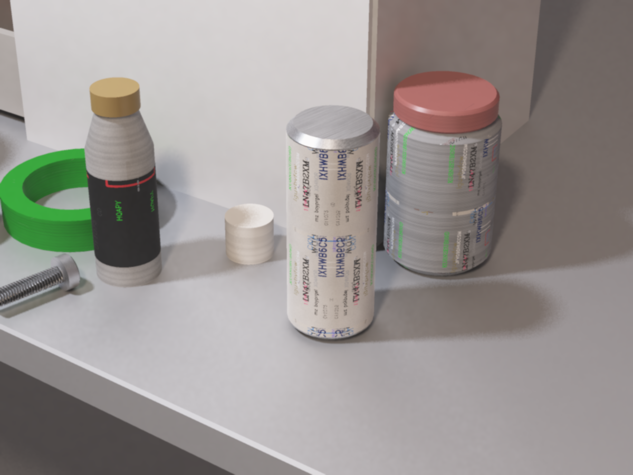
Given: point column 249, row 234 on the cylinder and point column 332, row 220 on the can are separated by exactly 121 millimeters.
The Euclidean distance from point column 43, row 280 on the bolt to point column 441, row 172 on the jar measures 257 millimeters.
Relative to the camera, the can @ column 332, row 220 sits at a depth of 722 millimeters.
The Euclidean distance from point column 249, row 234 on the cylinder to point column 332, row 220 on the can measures 121 millimeters.
